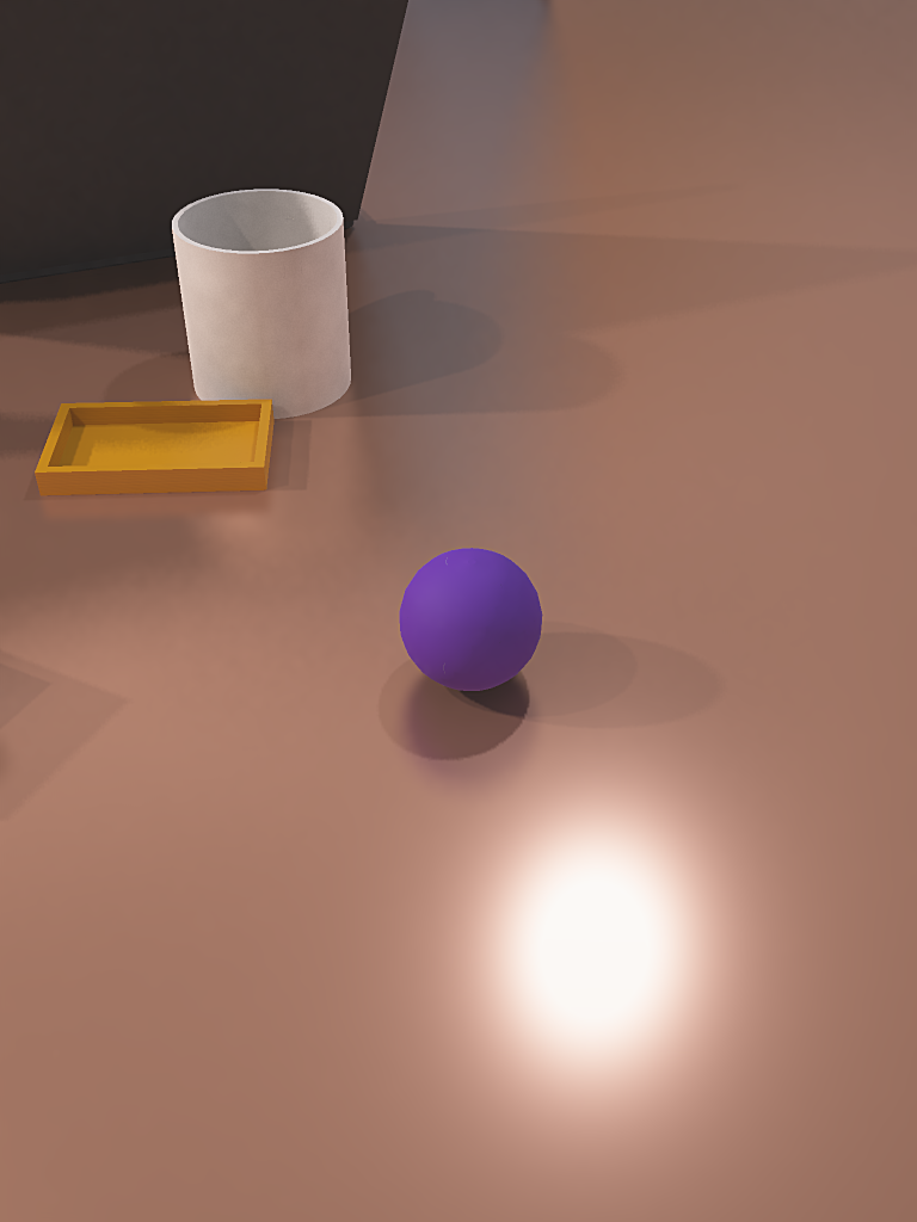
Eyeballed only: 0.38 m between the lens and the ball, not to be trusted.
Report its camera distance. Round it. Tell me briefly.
0.46 m, roughly.
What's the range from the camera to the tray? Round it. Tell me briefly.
Its depth is about 0.63 m.
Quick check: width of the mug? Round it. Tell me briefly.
My estimate is 0.09 m.
